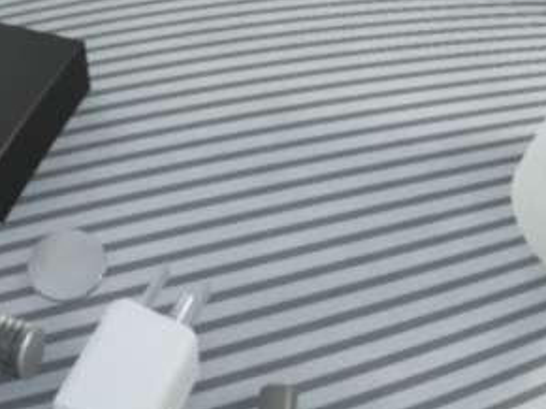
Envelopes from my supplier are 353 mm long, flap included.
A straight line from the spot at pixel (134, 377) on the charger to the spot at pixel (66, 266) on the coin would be 59 mm long.
